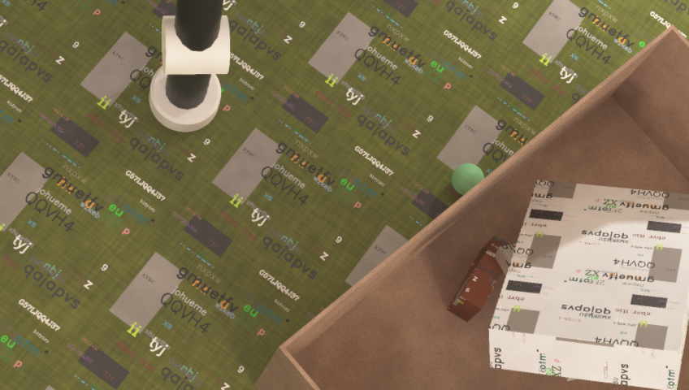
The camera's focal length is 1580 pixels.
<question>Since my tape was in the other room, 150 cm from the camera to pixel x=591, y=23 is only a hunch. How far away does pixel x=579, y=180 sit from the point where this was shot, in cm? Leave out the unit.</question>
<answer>198</answer>
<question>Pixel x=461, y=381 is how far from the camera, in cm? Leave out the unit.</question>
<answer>188</answer>
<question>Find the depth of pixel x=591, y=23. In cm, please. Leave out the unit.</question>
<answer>205</answer>
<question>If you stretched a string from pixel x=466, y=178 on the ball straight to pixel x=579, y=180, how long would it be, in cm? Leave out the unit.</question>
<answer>16</answer>
